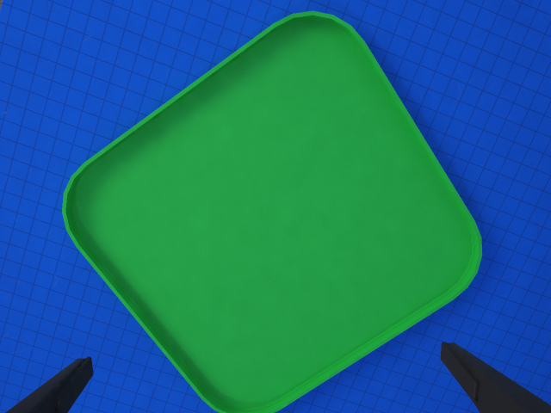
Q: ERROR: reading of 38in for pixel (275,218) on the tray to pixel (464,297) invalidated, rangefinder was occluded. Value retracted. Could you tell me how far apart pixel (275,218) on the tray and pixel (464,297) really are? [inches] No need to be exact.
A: about 6in
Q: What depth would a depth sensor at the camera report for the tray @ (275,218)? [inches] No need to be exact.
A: about 11in
